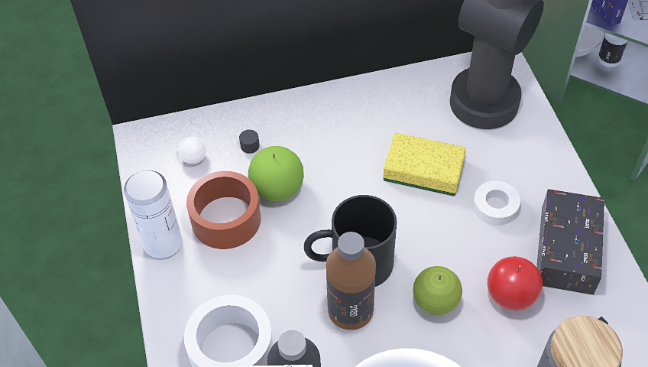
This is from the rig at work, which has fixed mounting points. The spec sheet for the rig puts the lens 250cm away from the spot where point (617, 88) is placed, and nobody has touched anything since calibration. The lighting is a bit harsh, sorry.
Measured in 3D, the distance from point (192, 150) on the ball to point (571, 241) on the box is 52.8cm.
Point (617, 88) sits 250cm from the camera.
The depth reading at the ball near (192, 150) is 122.5cm.
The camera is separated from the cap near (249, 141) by 125cm.
